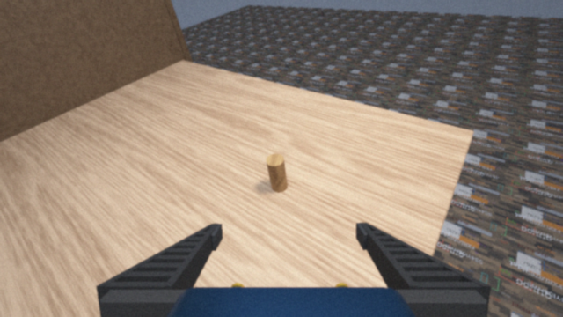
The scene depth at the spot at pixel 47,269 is 35.1 cm.
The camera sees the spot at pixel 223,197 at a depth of 41.4 cm.
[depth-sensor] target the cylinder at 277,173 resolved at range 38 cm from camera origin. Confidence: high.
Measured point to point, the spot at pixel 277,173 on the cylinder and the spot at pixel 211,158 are 18.2 cm apart.
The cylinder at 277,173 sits 38 cm from the camera.
